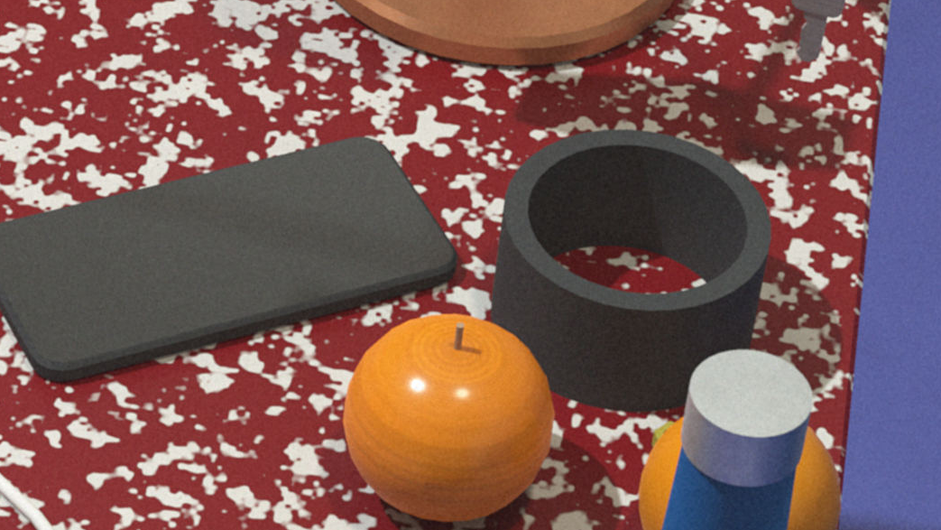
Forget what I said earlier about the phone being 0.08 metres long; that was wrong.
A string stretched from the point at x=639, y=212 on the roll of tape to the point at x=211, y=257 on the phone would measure 0.15 metres.
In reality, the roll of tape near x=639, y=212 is 0.09 metres wide.
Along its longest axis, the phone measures 0.16 metres.
